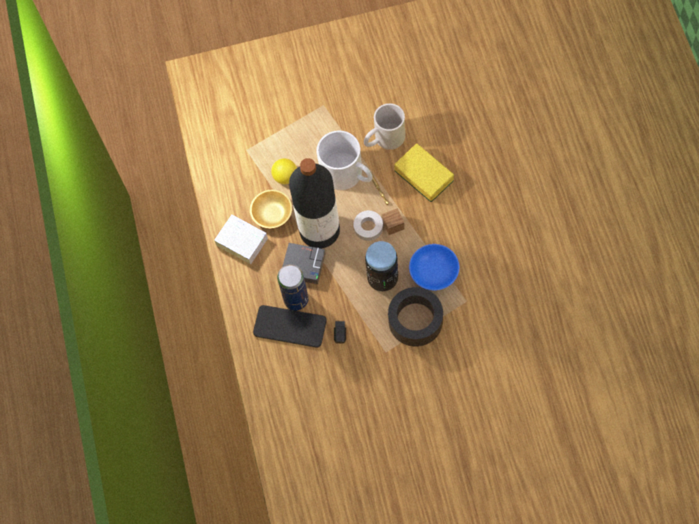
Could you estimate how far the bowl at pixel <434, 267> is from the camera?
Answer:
2.71 m
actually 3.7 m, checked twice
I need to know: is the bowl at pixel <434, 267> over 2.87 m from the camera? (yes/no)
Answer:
Yes
